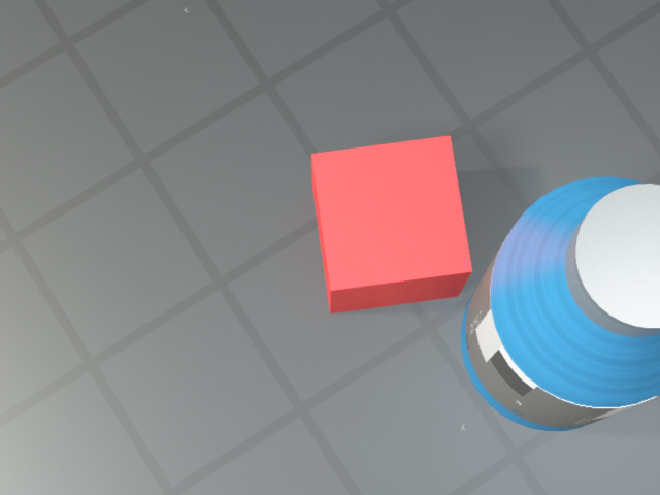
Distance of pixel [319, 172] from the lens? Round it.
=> 36 cm
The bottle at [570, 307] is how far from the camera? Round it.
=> 28 cm
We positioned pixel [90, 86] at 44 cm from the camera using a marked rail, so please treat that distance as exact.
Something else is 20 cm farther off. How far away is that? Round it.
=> 64 cm
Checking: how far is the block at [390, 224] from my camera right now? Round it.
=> 39 cm
